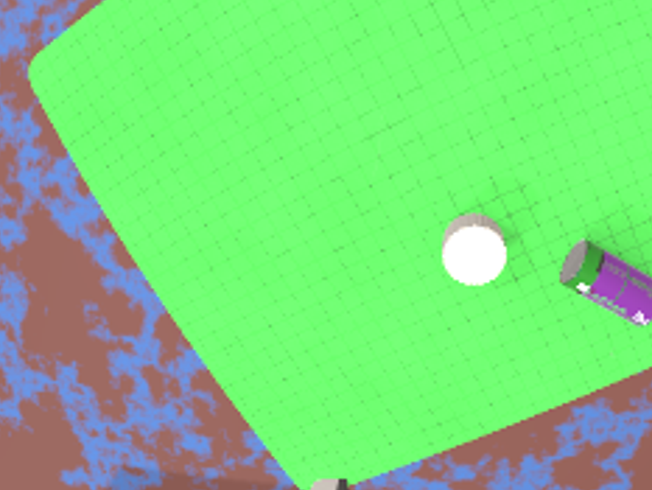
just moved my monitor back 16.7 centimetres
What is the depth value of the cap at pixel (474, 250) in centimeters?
Approx. 30.8 centimetres

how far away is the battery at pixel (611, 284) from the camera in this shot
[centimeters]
Approx. 29.5 centimetres

